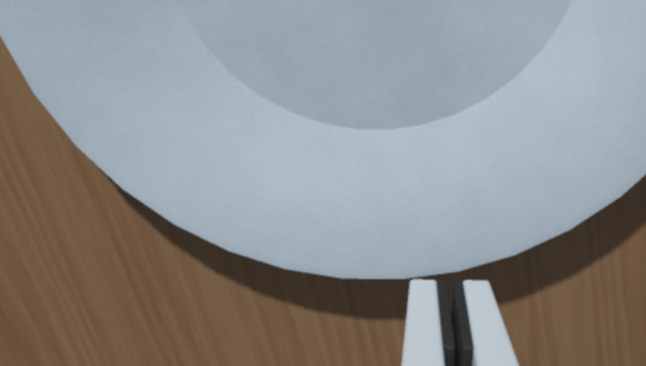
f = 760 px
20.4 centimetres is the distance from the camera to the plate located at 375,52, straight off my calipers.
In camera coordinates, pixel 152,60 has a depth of 20.5 centimetres.
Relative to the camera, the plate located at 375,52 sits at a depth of 20.4 centimetres.
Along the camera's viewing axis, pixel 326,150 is 21.5 centimetres out.
